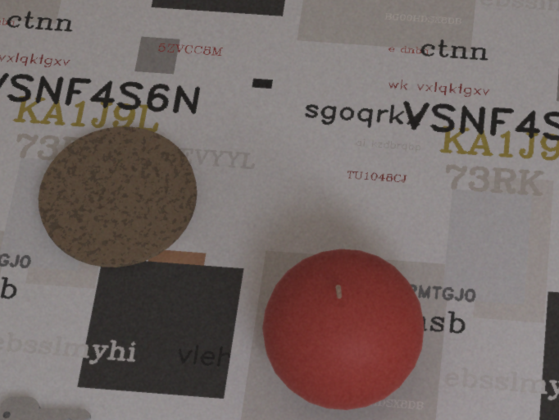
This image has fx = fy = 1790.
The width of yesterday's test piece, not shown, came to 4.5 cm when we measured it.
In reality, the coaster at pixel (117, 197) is 8.8 cm wide.
